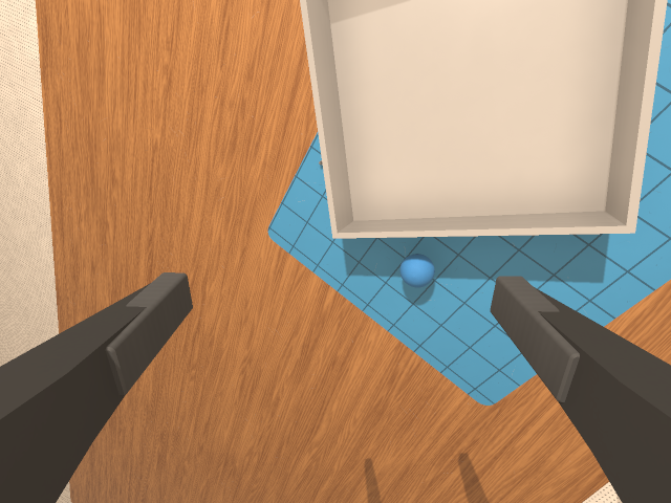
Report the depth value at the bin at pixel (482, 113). 30 cm or so.
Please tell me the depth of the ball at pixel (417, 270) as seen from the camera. Its depth is about 34 cm.
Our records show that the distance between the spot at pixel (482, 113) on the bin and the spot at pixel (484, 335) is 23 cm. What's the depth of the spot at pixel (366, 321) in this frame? Depth: 43 cm.
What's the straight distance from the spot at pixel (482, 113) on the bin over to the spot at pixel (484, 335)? 23 cm, going by the figure you gave.
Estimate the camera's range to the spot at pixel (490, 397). The camera is 40 cm from the spot at pixel (490, 397).
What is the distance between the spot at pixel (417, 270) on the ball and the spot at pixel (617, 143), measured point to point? 19 cm
